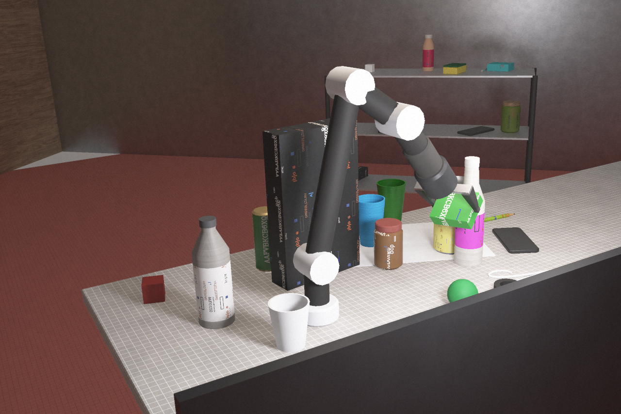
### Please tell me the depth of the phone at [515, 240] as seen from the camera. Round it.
151 centimeters or so.

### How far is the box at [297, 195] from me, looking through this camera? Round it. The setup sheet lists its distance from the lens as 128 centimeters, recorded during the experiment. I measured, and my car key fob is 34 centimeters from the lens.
It's 128 centimeters, as stated.

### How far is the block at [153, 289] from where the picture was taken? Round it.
129 centimeters.

